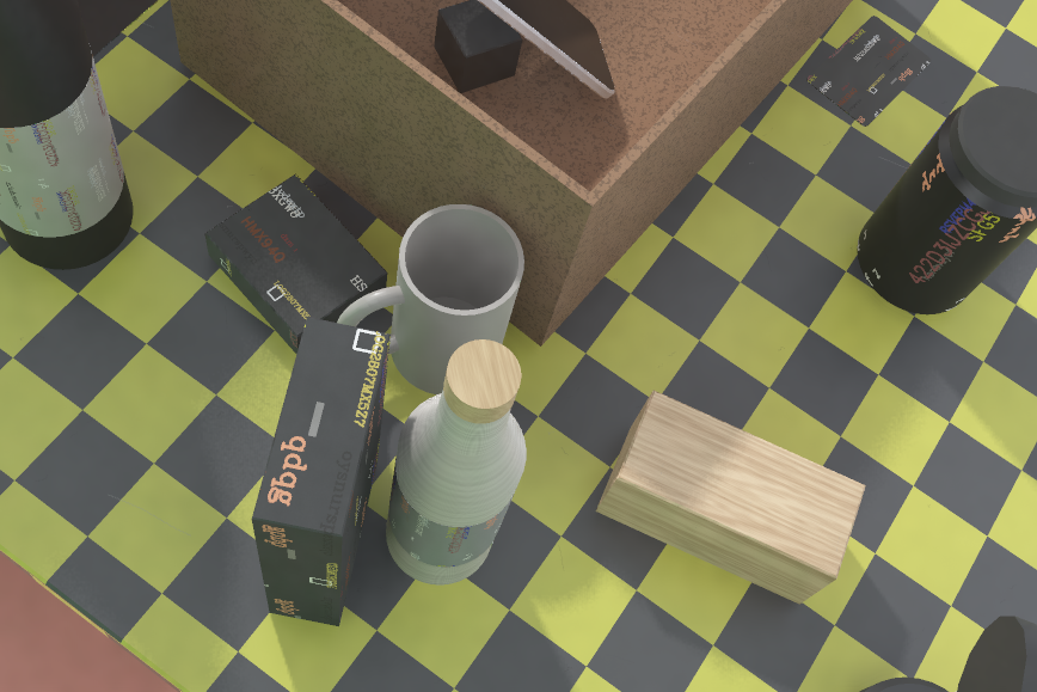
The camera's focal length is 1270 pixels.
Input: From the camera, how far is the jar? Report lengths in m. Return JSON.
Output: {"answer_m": 0.706}
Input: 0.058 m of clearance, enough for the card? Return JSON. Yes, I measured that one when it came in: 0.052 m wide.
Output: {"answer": true}
